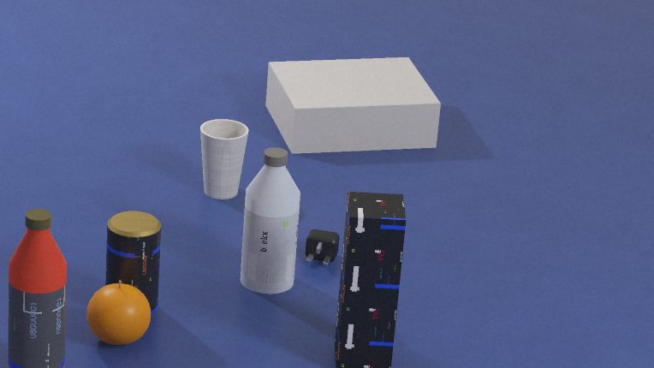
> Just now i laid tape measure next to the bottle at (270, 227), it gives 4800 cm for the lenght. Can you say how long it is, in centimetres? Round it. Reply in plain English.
It looks closer to 19 cm, so I'd double-check that 4800 cm.
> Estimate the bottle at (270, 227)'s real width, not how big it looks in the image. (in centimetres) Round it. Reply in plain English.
The bottle at (270, 227): about 7 cm.
